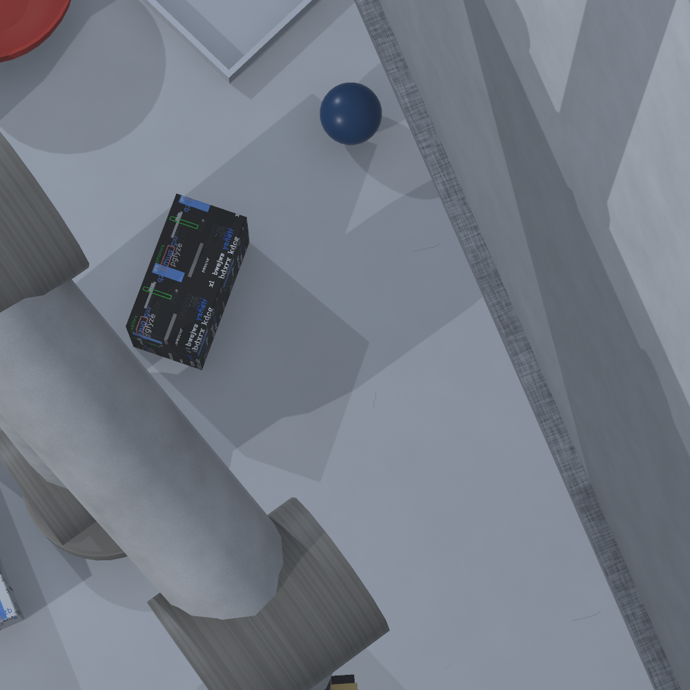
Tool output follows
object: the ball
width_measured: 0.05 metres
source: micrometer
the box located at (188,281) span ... 0.13 metres
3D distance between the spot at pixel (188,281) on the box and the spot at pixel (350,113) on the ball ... 0.2 metres
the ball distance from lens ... 1.62 metres
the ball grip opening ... 0.05 metres
